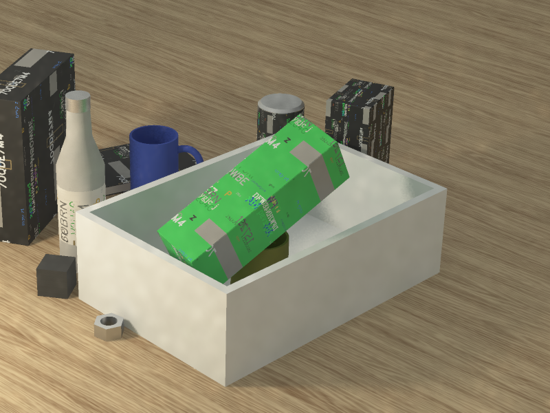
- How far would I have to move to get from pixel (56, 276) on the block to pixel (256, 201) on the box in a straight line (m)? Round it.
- ~0.3 m
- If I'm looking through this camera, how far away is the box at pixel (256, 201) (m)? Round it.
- ~1.6 m
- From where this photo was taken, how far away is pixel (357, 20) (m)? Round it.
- ~2.7 m
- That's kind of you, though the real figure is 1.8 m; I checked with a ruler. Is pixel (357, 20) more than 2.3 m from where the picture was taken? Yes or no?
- no
